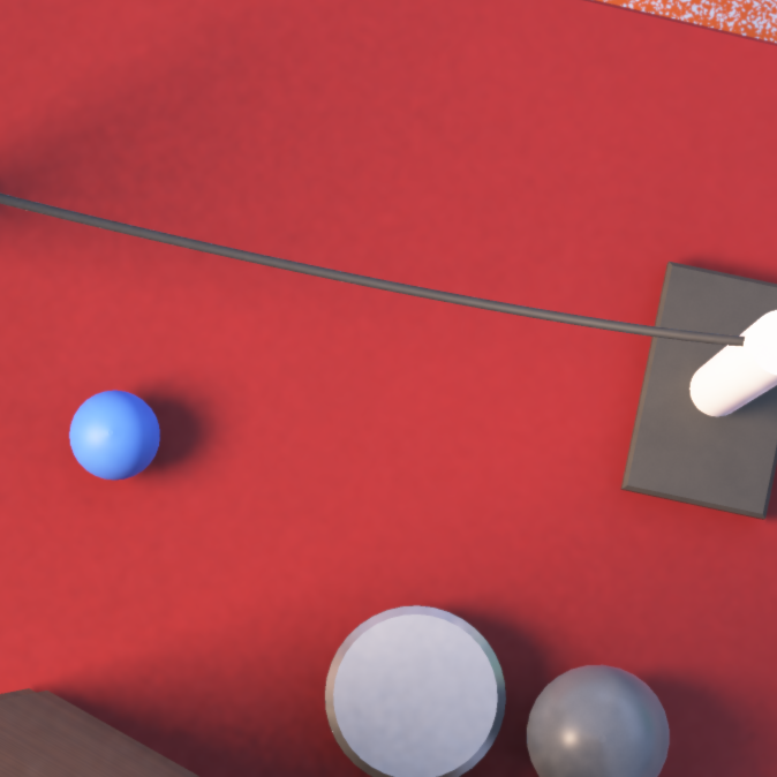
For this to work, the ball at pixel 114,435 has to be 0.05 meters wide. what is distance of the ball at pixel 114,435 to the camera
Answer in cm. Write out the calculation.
Real size ~ 4.2 cm
Opposite edges: (83, 404), (146, 466)
Apparent size = sqrt((146 - 83)**2 + (466 - 404)**2) = 88 px
Focal length ~ 3150 px
Distance from the camera = focal length * real size / apparent size = 3150 * 4.2 / 88 = 150.3 cm
